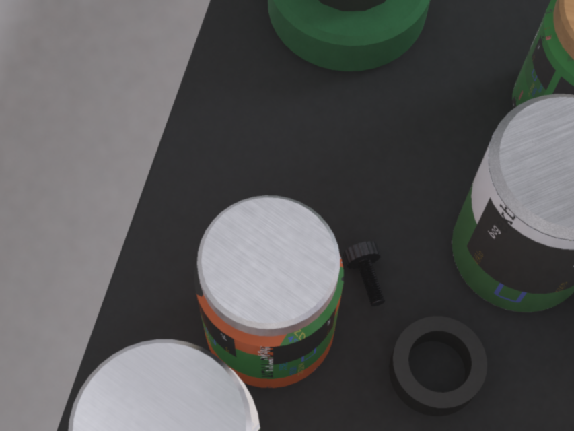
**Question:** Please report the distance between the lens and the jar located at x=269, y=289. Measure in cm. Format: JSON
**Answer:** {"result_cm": 42.6}

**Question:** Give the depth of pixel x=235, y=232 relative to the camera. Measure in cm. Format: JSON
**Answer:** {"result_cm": 43.6}

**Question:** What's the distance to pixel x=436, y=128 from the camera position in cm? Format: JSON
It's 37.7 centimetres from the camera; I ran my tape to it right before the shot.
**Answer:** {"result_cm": 37.7}

